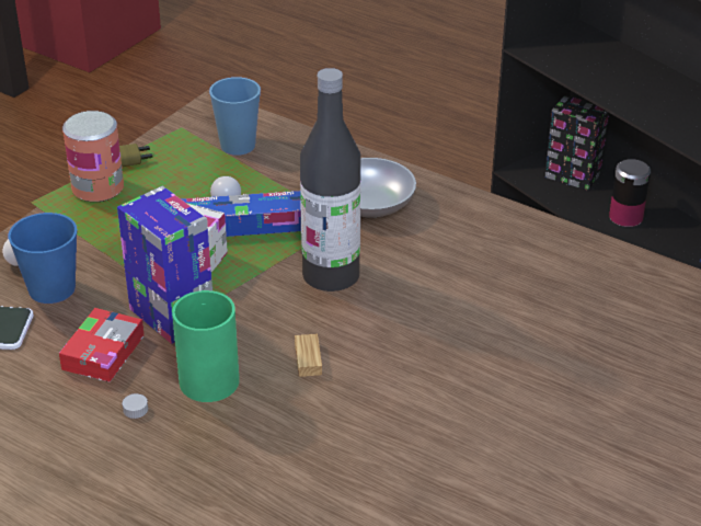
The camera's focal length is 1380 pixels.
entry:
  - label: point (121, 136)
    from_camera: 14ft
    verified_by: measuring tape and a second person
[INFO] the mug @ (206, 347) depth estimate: 6ft.
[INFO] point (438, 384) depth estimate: 7ft.
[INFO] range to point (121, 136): 14ft.
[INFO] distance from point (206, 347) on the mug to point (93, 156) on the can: 2ft.
